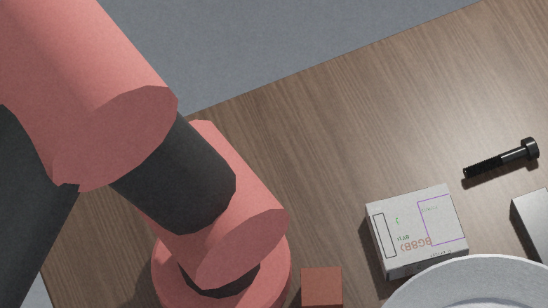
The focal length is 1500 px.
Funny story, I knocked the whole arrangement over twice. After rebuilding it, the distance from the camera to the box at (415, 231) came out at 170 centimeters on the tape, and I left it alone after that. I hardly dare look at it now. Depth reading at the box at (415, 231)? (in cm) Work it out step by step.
Distance from the camera ≈ 170.0 cm (from the question)
No estimate is needed, so the answer is 170.0 cm.
